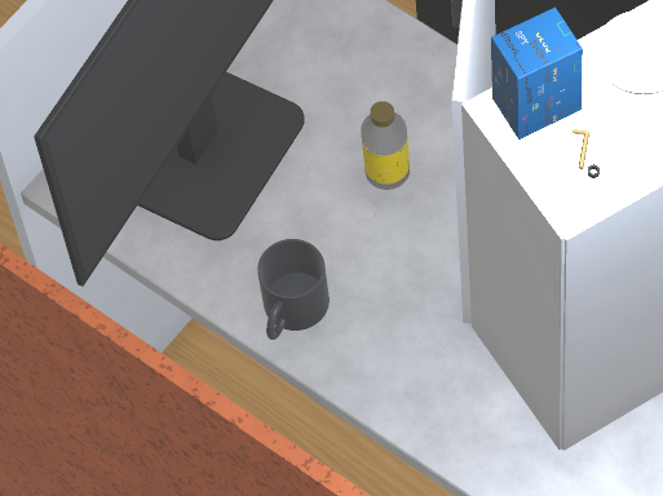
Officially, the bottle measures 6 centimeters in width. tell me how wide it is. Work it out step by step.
Real size = 6.0 cm (from the question)
No estimate is needed, so the answer is 6.0 cm.
